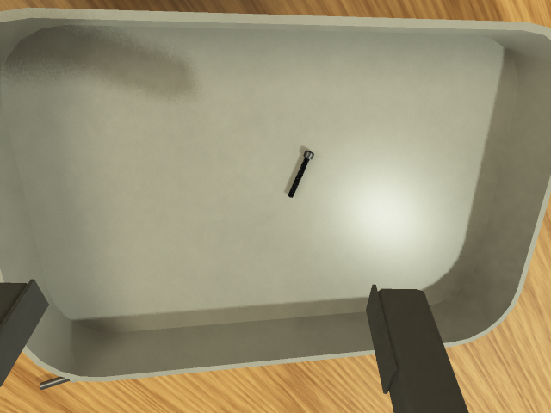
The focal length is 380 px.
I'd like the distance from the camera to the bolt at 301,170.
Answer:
roughly 0.182 meters
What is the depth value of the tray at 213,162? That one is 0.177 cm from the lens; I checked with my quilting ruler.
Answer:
I think there's been a mix-up: it looks like 0.177 meters, not 0.177 cm.
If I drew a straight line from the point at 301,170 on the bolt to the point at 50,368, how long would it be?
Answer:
roughly 0.145 meters
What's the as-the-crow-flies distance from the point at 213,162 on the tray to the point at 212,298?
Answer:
roughly 0.076 meters
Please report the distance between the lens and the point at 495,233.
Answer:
roughly 0.207 meters
